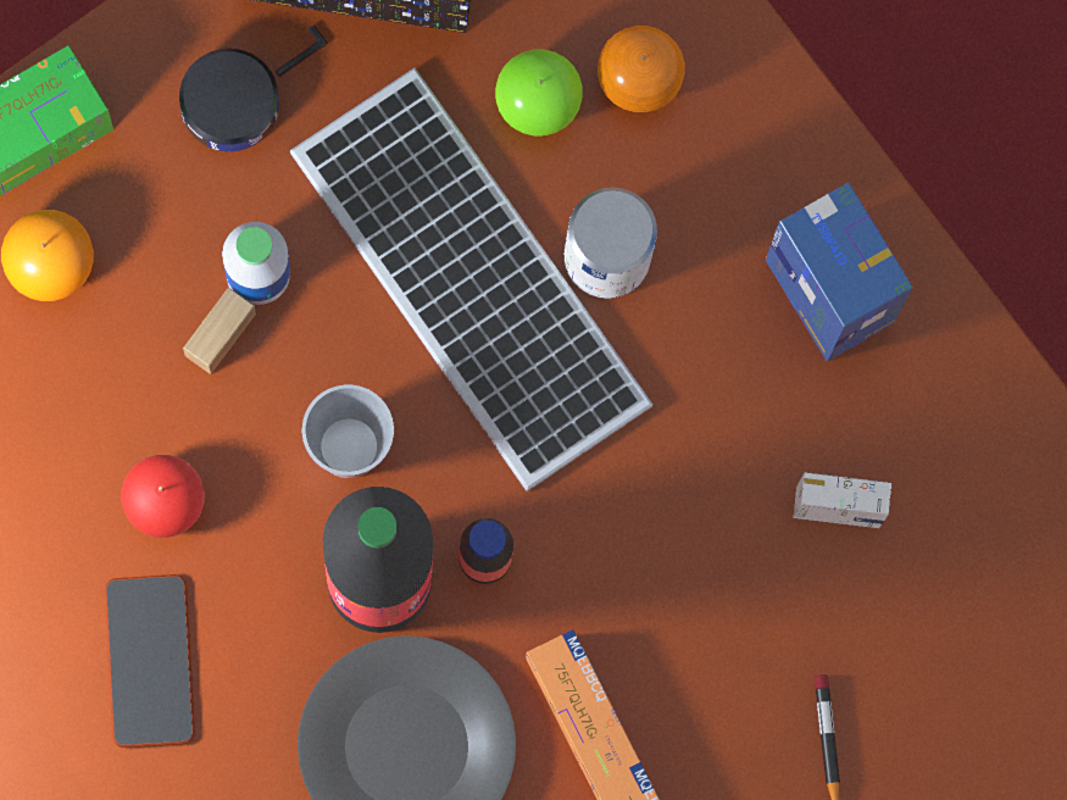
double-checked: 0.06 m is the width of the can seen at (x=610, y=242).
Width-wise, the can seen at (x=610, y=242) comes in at 0.06 m.
